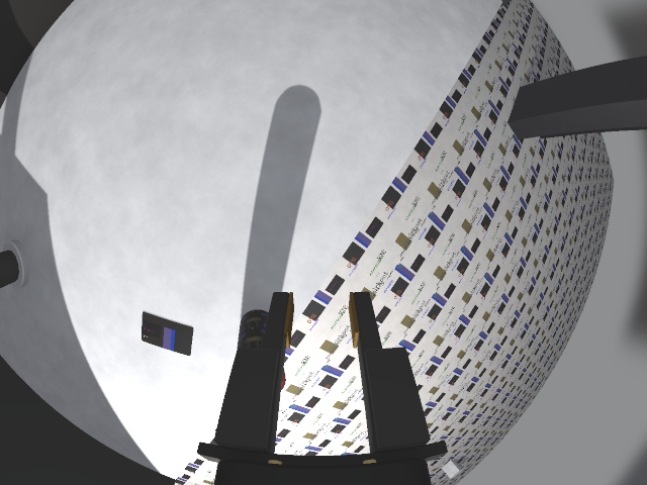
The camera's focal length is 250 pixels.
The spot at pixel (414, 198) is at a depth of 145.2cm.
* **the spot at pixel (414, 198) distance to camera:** 145.2cm
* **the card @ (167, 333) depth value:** 36.9cm
